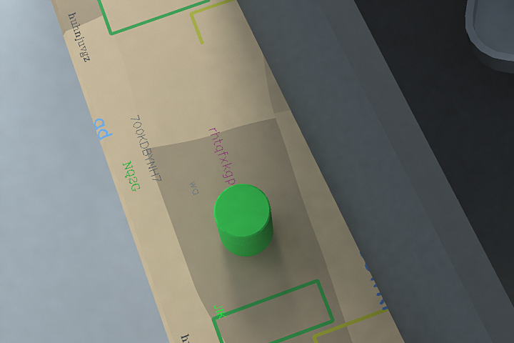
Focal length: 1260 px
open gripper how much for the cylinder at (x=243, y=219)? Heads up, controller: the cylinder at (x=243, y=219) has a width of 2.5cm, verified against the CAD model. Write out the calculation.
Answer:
Physical size = 2.5 cm (your figure)
There's nothing to calculate: the width is 2.5 cm.
